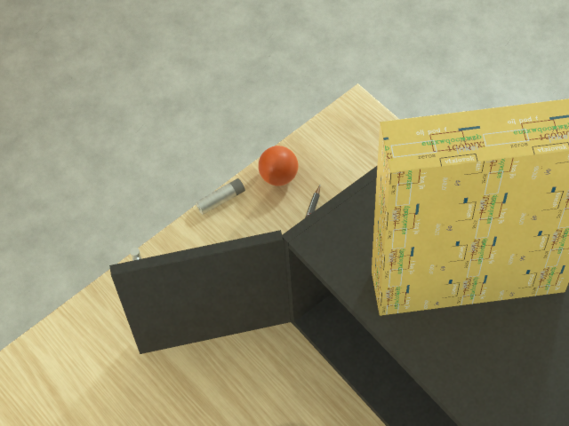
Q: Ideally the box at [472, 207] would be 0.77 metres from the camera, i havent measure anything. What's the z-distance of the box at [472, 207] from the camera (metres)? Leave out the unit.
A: 1.092
